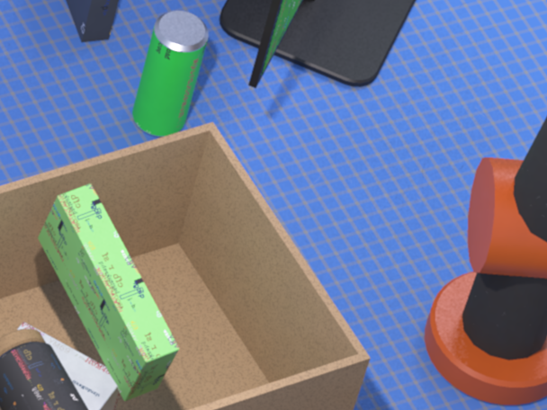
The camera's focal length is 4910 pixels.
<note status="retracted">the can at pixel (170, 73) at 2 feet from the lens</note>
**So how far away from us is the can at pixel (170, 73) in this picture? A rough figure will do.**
16 feet

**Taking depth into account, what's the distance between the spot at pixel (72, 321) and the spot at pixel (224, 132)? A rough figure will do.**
1 foot

